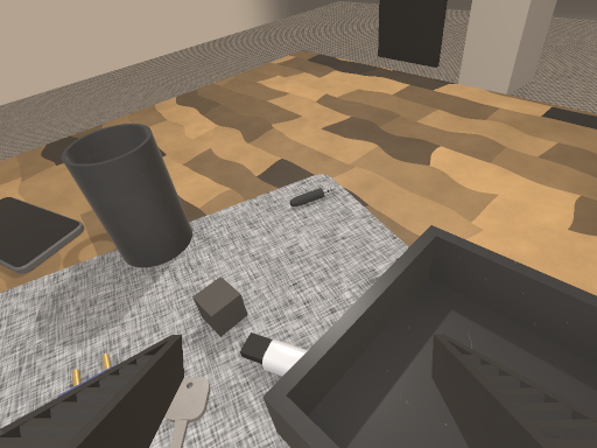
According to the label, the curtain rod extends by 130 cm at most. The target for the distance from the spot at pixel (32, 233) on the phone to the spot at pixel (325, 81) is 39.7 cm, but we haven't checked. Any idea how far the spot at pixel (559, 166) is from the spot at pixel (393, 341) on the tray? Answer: ~27.1 cm.
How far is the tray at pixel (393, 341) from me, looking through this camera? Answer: ~23.1 cm.
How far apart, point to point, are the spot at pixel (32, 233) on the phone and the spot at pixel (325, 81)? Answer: ~47.6 cm.
